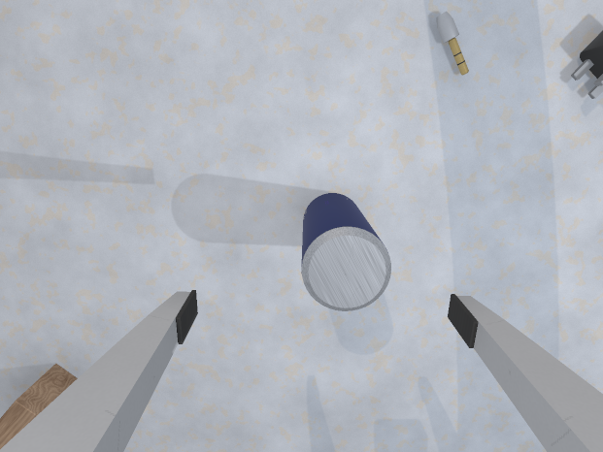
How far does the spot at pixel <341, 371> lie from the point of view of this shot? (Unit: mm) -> 384
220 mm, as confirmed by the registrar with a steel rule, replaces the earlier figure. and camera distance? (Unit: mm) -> 220
